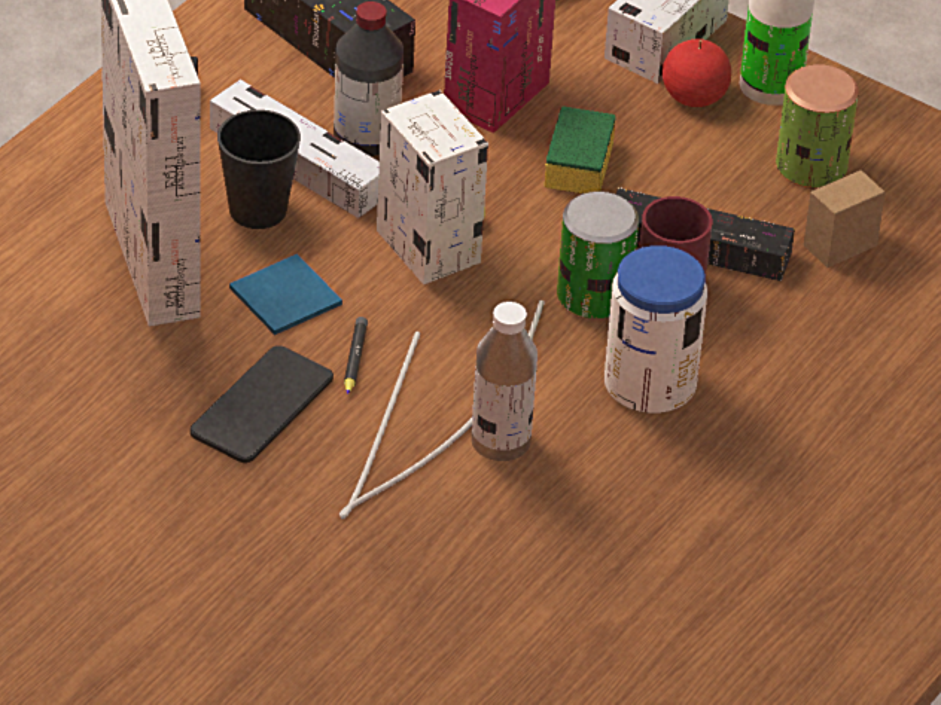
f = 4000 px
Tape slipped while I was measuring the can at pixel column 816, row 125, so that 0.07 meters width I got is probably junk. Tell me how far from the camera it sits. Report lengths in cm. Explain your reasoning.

Actual size ≈ 7.2 cm
Endpoints: (780, 121), (851, 130)
Size in pixels = √((851 − 780)² + (130 − 121)²) = 72 px
Distance = focal length × actual size / size in pixels = 4000 × 7.2 / 72 = 400.0 cm
